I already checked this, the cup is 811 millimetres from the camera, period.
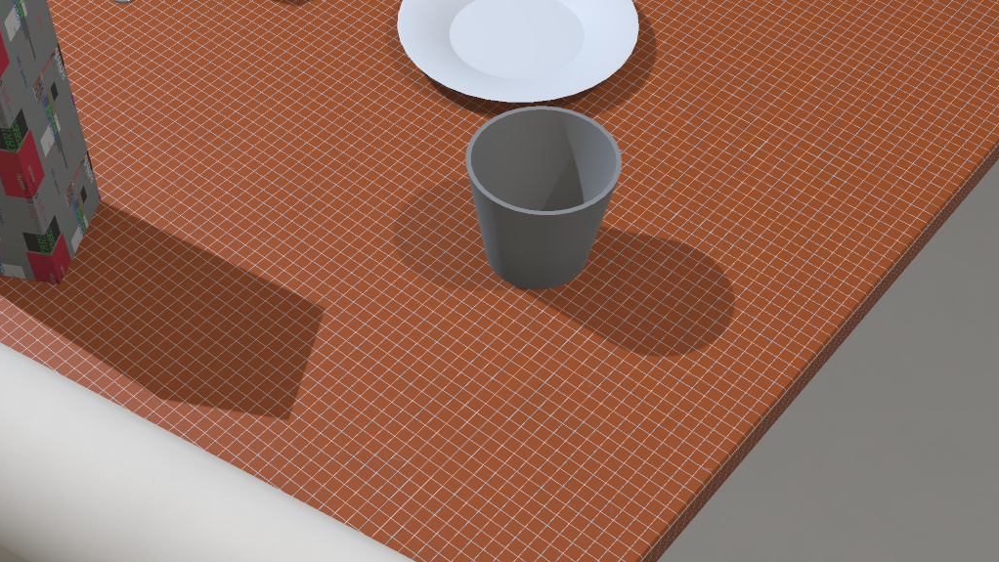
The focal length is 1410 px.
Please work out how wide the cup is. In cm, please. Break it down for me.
Distance ~ 81.1 cm, as given
Endpoints: (467, 168), (601, 220)
Span in pixels = sqrt((601 - 467)**2 + (220 - 168)**2) = 144 px
Real span = distance * span in pixels / focal length = 81.1 * 144 / 1410 = 8.3 cm
